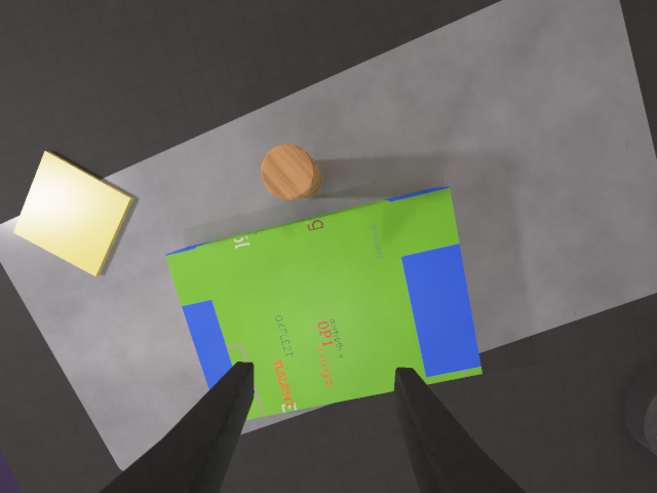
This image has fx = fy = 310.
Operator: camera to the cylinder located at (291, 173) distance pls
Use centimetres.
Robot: 15.7 centimeters
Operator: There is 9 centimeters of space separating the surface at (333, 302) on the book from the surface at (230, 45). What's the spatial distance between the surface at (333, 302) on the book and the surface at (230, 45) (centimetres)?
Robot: 9 centimeters
